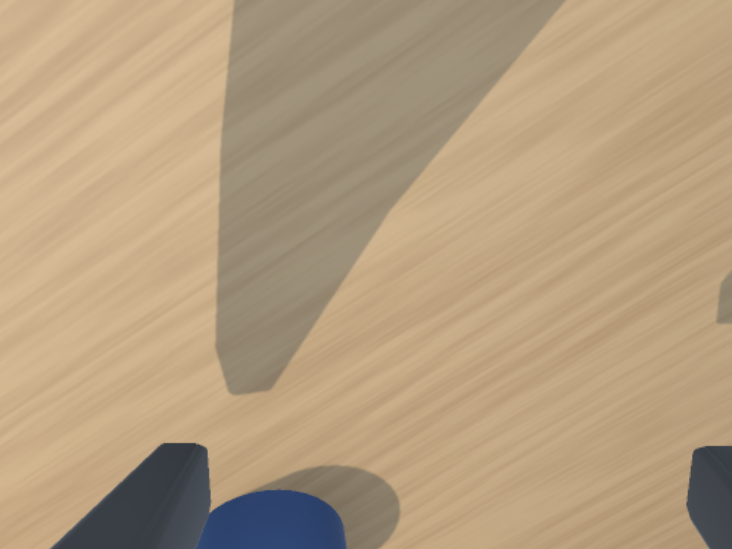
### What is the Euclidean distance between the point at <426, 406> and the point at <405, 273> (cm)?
3.3

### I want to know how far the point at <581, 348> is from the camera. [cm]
14.7

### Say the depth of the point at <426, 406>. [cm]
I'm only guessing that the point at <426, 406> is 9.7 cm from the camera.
14.9

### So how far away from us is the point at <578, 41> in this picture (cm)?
11.2

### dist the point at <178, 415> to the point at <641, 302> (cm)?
9.2

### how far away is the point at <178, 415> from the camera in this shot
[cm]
14.1

